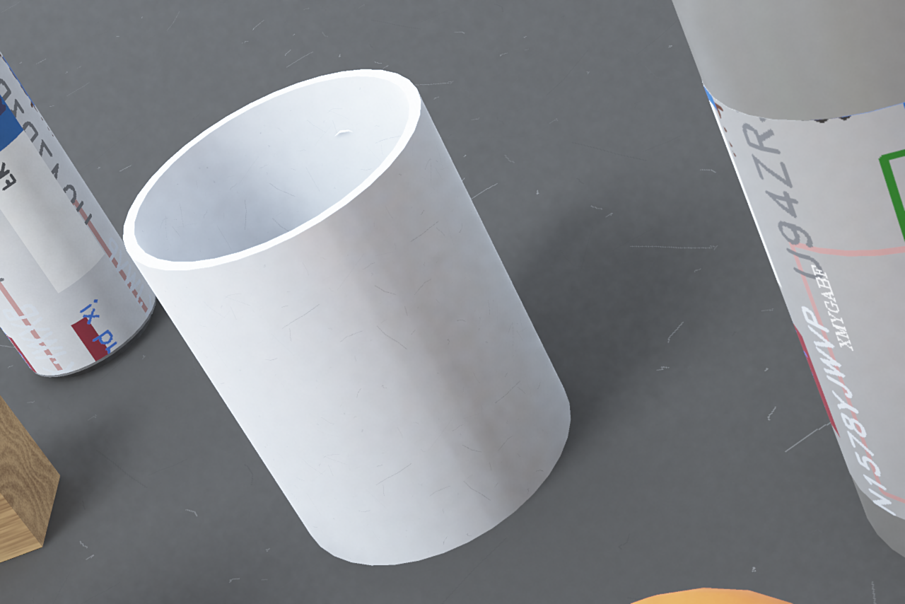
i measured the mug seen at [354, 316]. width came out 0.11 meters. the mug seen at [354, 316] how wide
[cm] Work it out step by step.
True size ≈ 11.0 cm (as stated)
There's nothing to calculate: the width is 11.0 cm.
